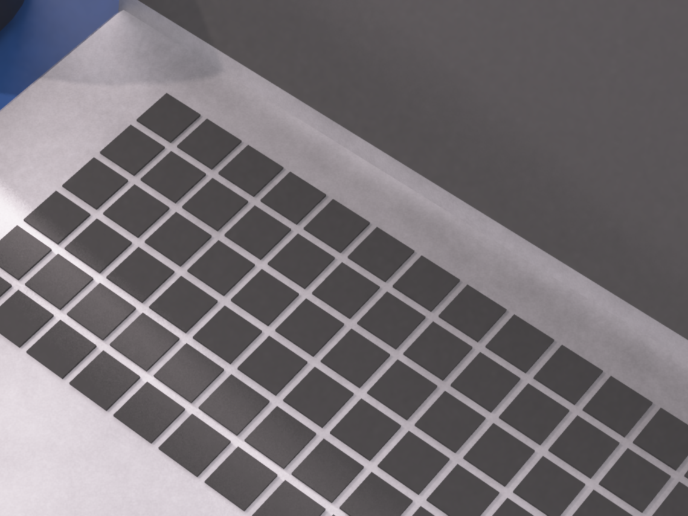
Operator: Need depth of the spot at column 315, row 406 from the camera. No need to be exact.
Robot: 60 cm
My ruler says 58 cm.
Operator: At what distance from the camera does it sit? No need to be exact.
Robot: 58 cm
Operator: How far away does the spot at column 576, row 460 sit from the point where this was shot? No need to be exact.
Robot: 57 cm
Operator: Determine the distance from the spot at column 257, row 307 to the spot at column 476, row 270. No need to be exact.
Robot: 7 cm
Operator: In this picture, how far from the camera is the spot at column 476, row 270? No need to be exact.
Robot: 61 cm
